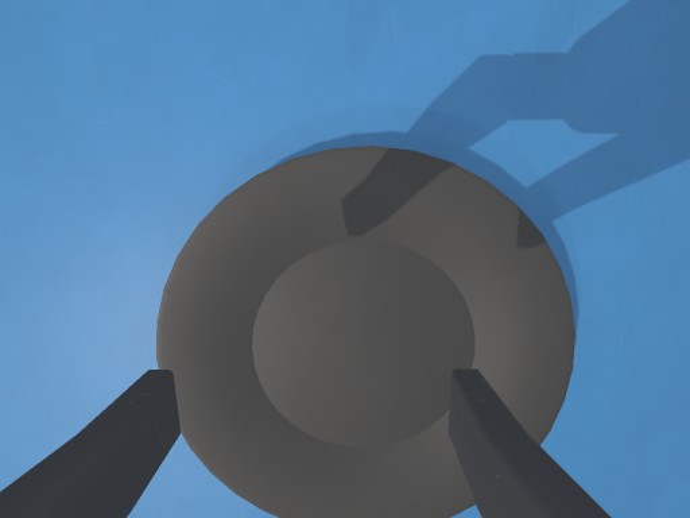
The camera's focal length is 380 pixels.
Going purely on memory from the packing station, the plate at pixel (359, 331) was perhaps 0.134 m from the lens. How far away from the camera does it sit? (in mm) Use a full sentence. The depth of the plate at pixel (359, 331) is 214 mm.
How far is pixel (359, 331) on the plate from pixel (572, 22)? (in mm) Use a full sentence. The direct distance between pixel (359, 331) on the plate and pixel (572, 22) works out to 189 mm.
